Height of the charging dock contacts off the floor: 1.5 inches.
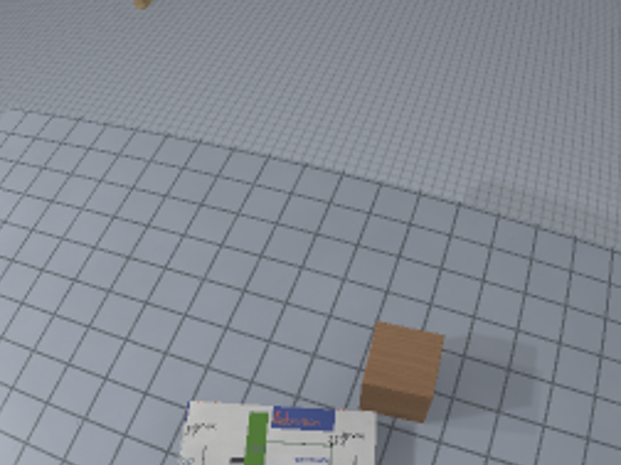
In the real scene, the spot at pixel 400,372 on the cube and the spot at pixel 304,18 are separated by 61.7 inches, point to point.
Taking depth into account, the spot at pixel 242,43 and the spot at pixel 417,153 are 24.2 inches apart.
